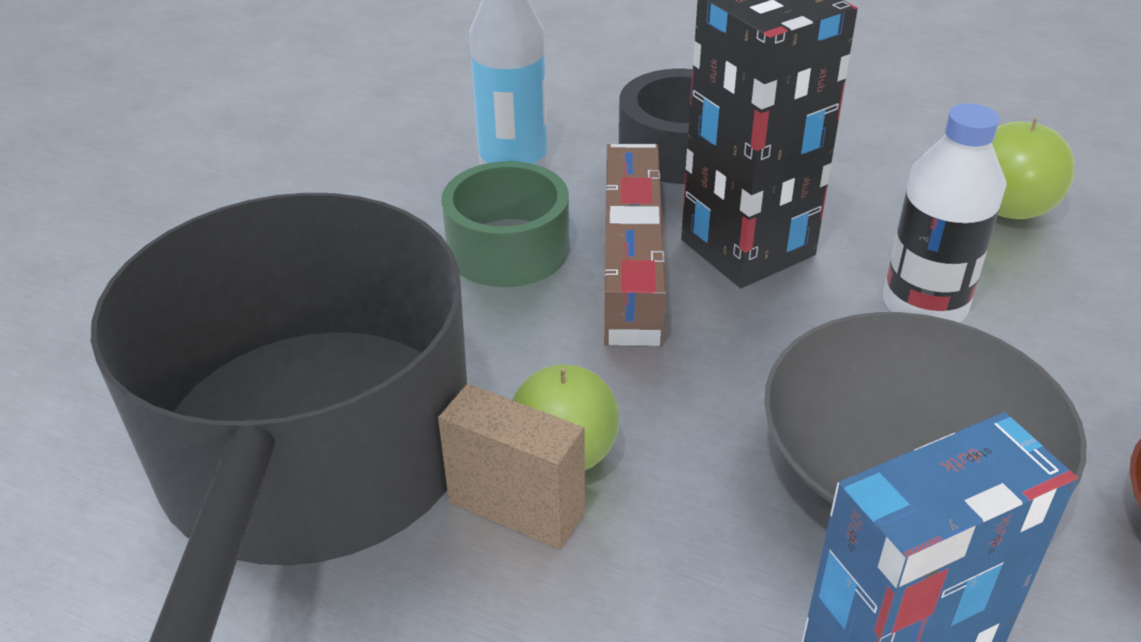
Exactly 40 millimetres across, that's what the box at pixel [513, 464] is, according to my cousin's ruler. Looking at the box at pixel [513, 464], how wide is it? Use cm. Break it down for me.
Actual span = 4.0 cm (your figure)
There's nothing to calculate: the width is 4.0 cm.
